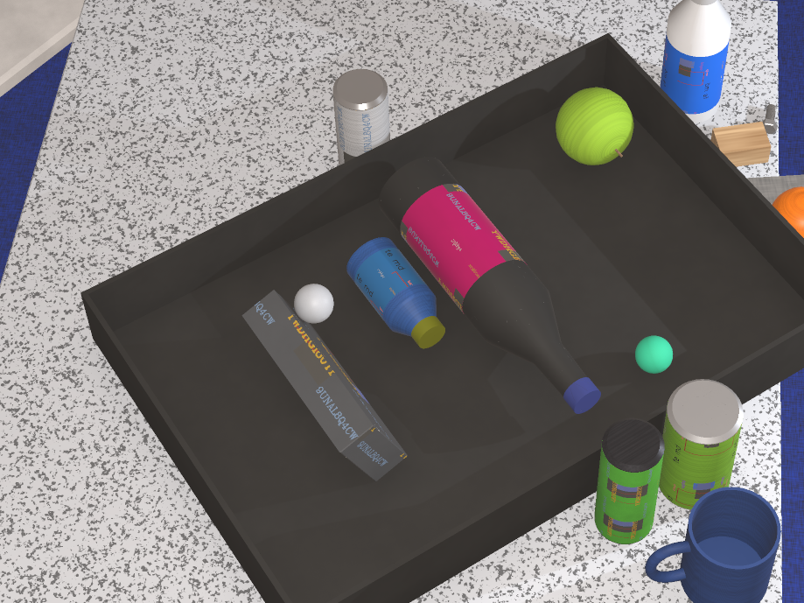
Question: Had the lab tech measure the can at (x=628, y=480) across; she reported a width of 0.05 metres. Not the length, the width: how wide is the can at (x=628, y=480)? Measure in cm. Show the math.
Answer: Real size = 5.0 cm (given)
There's nothing to calculate: the width is 5.0 cm.
